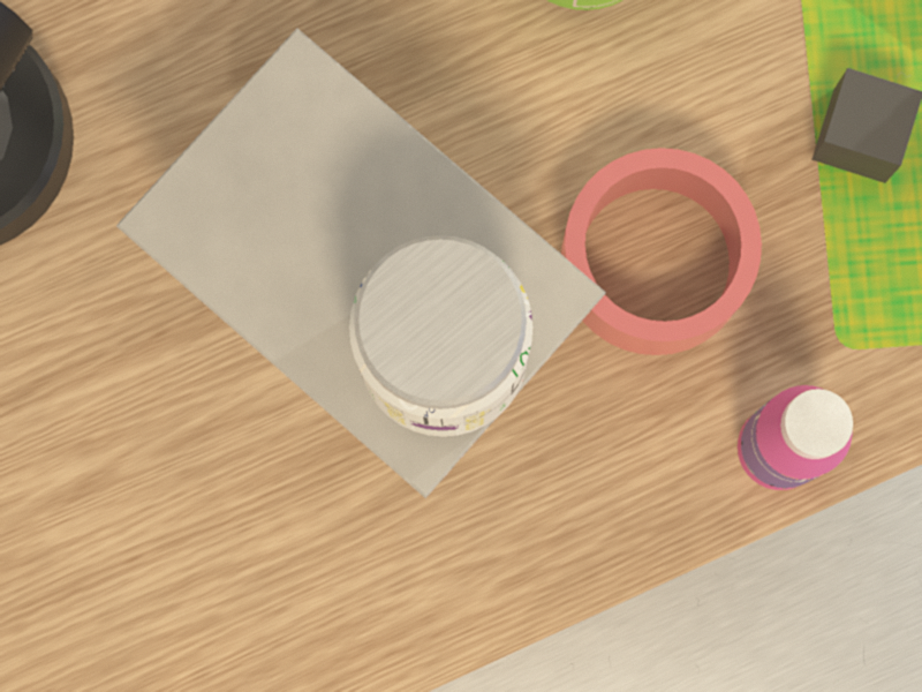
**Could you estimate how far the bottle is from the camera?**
35.9 inches

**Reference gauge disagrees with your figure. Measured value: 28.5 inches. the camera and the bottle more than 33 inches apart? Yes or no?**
no

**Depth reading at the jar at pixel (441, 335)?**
24.7 inches

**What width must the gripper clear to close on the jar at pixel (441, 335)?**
2.3 inches

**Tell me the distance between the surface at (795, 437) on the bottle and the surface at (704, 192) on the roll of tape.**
5 inches

